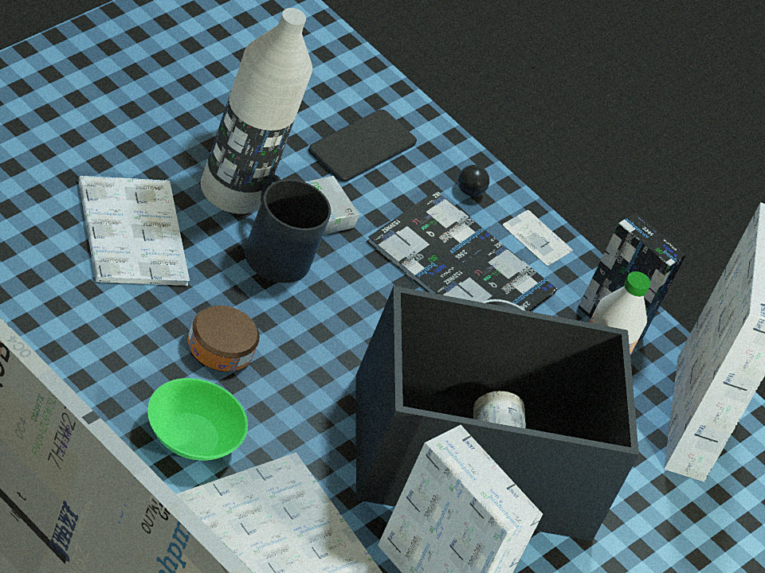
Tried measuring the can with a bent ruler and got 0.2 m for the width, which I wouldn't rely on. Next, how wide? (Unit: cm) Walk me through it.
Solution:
Depth ≈ 369.6 cm
Opposite edges: (190, 327), (255, 349)
Size in the image = √((255 − 190)² + (349 − 327)²) = 69 px
Focal length ≈ 3020 px
Physical size = depth × size in the image ÷ focal length = 369.6 × 69 ÷ 3020 = 8.4 cm
